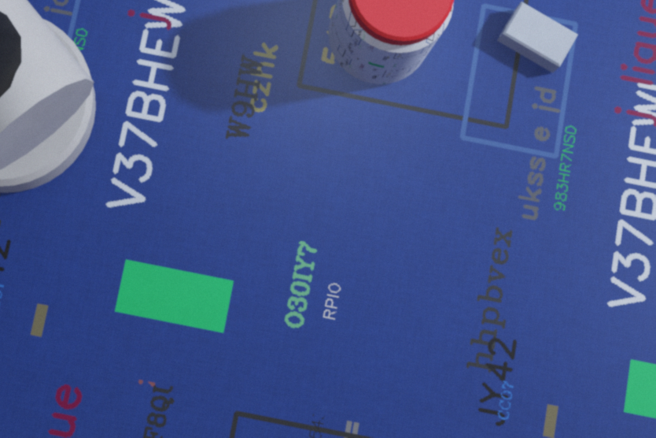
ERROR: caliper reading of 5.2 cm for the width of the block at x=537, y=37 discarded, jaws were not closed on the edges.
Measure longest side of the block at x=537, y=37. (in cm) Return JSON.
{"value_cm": 4.6}
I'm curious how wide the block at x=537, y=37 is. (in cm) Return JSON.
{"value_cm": 3.1}
